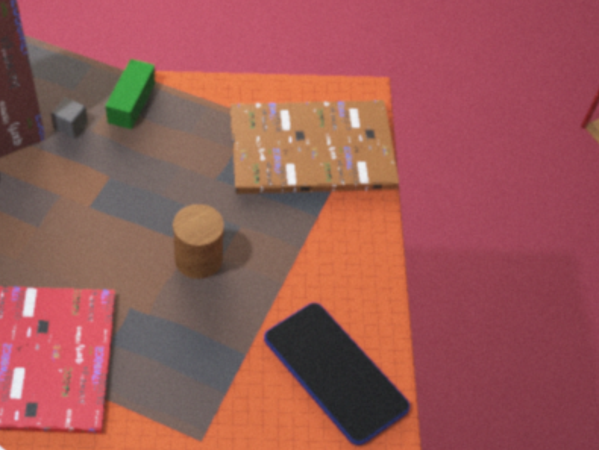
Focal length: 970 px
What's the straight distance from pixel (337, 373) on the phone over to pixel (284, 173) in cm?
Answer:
24.8
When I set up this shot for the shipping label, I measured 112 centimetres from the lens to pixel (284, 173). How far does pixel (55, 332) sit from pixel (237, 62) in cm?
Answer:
165.1
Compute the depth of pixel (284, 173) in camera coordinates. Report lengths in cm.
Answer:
112
